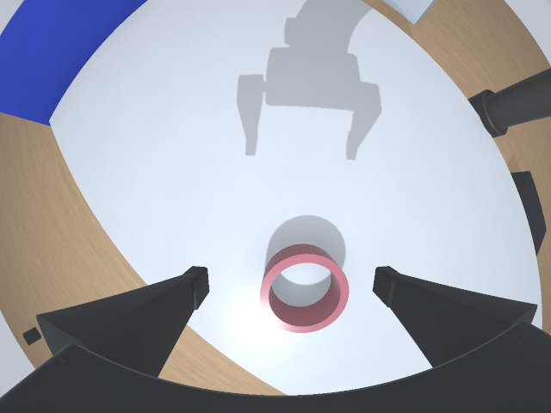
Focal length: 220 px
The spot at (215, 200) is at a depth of 25.7 centimetres.
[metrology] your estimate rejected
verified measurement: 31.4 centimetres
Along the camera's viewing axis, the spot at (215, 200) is 31.4 centimetres out.
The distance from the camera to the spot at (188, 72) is 30.7 centimetres.
